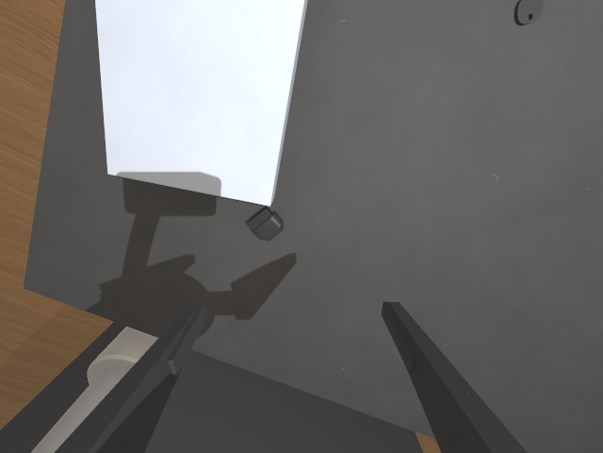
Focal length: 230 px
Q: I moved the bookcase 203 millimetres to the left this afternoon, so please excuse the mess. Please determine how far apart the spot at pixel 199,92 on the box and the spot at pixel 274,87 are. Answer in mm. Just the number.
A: 56
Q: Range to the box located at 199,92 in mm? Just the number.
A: 169
